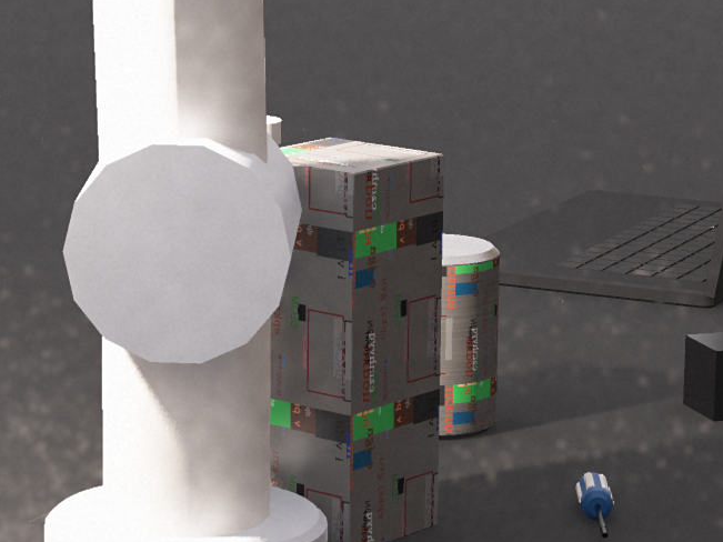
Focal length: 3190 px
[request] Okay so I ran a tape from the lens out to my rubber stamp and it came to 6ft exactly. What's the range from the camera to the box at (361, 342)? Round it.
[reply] ~5ft
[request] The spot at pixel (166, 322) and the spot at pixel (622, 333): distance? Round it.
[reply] ~2ft
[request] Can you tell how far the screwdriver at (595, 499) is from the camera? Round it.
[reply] ~6ft
